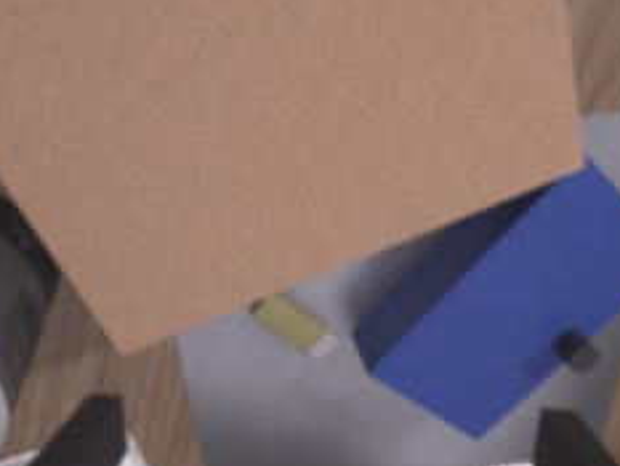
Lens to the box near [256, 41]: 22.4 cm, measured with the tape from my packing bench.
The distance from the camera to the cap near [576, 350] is 30.6 cm.
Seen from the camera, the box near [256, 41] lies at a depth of 22.4 cm.
